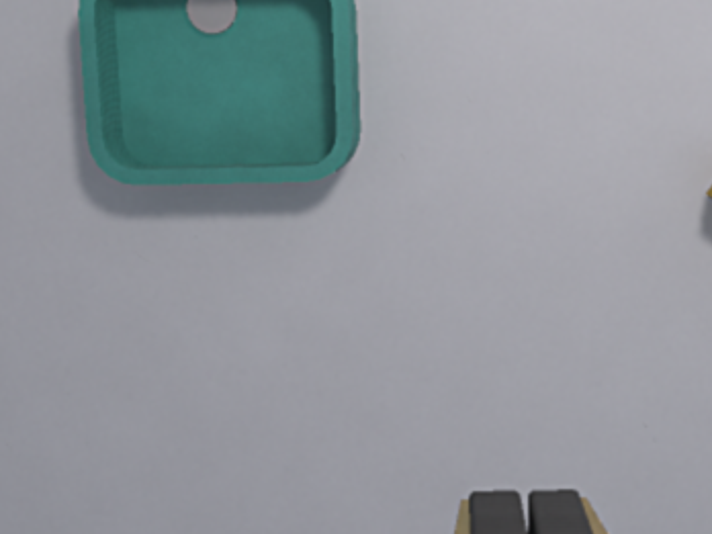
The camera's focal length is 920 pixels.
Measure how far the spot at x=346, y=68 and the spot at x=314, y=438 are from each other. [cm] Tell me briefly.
Just about 17.9 centimeters.
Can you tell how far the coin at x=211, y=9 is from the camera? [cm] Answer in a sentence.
Its depth is about 41.8 centimeters.
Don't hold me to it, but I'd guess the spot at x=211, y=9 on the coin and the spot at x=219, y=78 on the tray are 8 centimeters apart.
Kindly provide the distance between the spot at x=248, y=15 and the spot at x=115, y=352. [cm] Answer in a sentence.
I get 17.3 centimeters.
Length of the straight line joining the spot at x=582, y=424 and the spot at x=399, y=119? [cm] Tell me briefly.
Somewhere around 16.8 centimeters.
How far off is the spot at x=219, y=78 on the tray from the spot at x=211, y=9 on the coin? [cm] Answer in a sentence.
My estimate is 3.1 centimeters.
